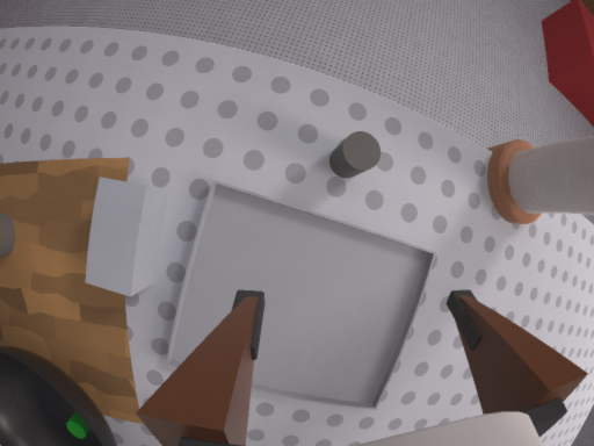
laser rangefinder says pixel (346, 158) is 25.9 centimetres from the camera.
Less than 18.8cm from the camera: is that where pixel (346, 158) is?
no
